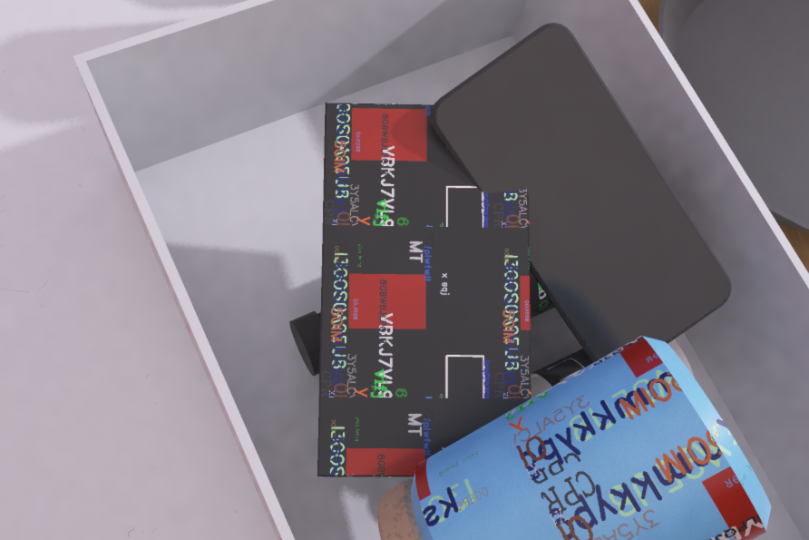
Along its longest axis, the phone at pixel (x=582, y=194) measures 15cm.
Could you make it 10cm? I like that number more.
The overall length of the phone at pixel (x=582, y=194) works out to 15cm.
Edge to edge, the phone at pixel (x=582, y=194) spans 6cm.
